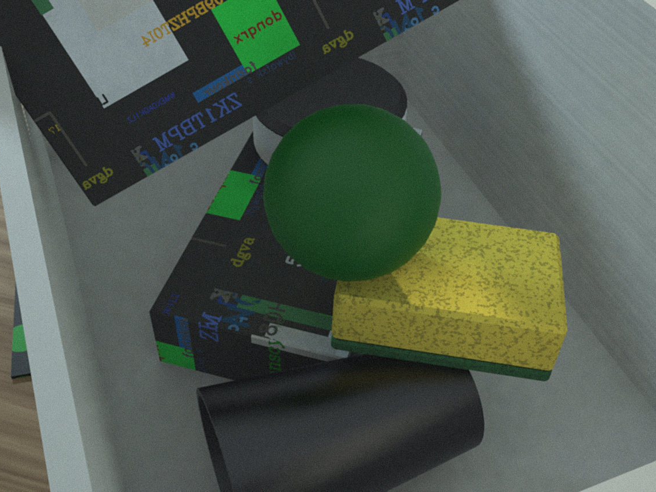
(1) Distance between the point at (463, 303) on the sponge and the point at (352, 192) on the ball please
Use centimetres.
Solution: About 7.2 centimeters
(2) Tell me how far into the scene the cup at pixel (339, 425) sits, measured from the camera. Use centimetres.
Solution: About 29.2 centimeters
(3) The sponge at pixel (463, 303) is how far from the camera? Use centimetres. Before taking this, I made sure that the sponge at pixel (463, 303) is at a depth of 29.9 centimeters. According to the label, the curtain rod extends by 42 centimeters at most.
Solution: 29.9 centimeters
